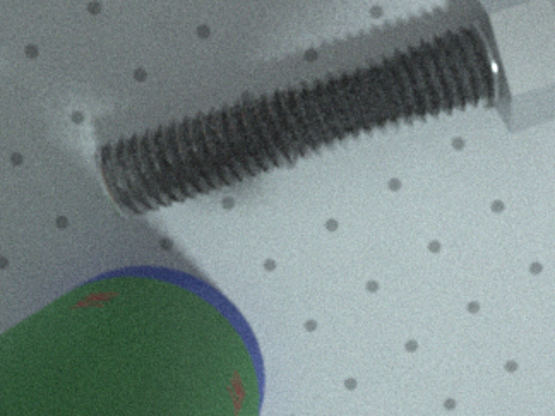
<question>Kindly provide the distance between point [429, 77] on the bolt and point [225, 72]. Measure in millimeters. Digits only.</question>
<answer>55</answer>
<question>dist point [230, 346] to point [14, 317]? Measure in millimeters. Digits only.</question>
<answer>67</answer>
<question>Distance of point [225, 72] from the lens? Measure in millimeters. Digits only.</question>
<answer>215</answer>
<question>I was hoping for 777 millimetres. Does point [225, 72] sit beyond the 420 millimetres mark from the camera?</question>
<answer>No</answer>
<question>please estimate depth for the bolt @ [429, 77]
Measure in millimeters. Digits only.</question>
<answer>187</answer>
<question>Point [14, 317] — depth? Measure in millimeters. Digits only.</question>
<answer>228</answer>
